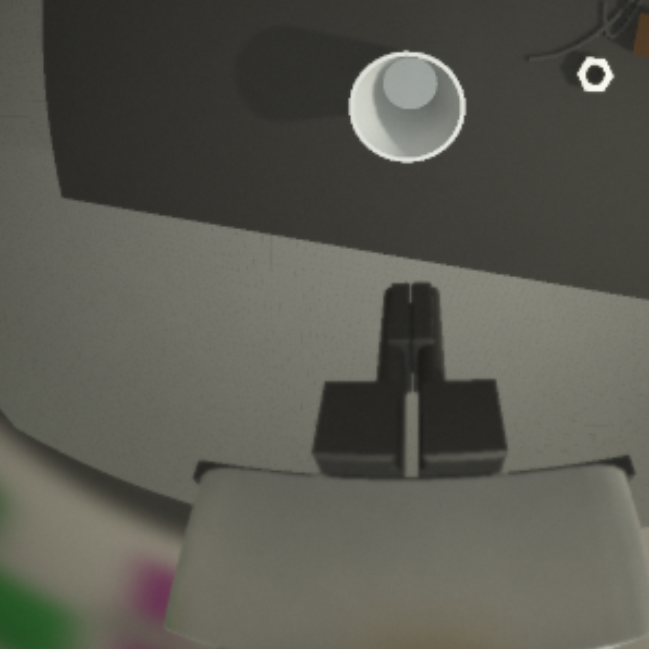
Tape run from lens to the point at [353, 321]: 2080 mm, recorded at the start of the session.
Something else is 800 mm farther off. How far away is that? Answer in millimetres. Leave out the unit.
2880

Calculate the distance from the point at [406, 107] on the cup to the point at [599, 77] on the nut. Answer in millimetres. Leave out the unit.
233

